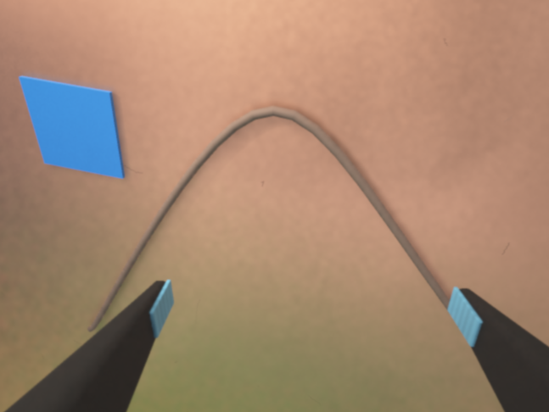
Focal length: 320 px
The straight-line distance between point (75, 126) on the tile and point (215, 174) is 0.081 m.
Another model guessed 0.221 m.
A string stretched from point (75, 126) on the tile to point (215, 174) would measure 0.081 m.
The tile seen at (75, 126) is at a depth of 0.182 m.
